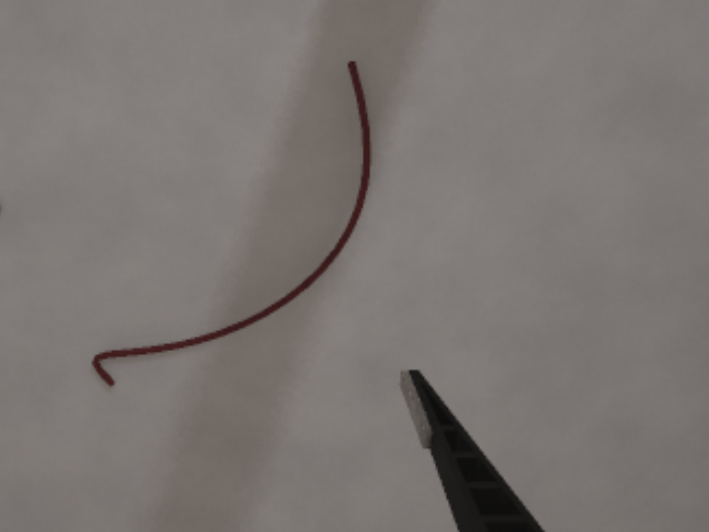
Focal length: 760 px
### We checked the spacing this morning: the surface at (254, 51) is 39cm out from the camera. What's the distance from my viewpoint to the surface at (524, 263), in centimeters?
48cm

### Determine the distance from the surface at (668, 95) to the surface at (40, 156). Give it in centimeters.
35cm

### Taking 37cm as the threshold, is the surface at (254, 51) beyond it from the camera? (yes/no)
yes

